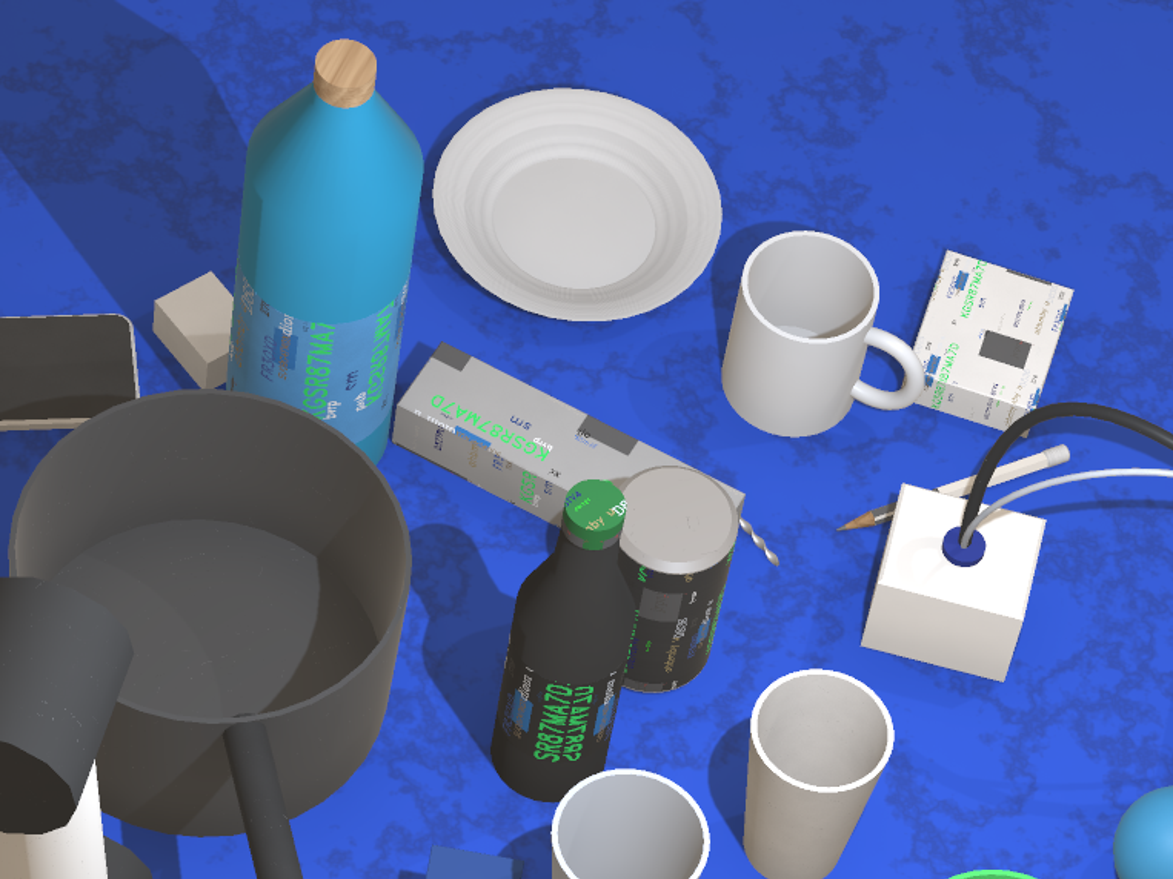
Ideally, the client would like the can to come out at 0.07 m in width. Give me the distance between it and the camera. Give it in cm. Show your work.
Physical size ≈ 5.2 cm
Endpoints: (624, 578), (725, 580)
Size in pixels = √((725 − 624)² + (580 − 578)²) = 101 px
Focal length ≈ 5590 px
Depth = focal length × physical size ÷ size in pixels = 5590 × 5.2 ÷ 101 = 287.8 cm
